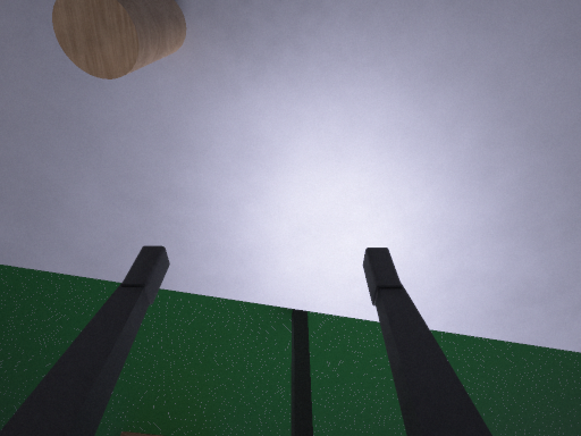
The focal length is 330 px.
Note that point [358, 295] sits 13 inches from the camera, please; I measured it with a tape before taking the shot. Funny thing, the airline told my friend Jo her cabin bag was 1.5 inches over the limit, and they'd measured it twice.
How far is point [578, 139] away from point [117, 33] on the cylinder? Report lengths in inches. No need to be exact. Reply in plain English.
12 inches
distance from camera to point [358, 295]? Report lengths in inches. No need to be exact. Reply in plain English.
From what you told me, 13 inches.
